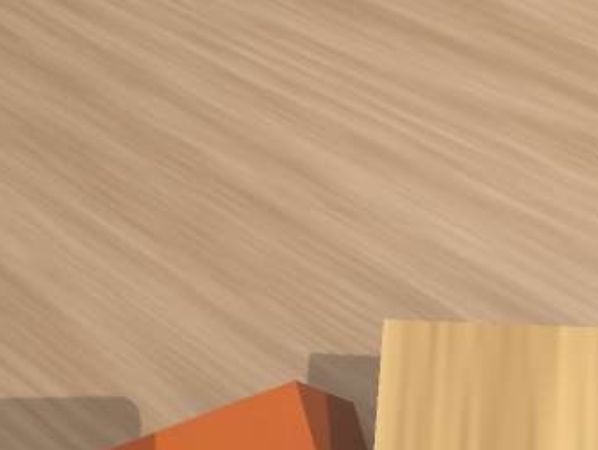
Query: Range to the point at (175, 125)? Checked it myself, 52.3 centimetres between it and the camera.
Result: Relative to the camera, the point at (175, 125) sits at a depth of 52.3 centimetres.
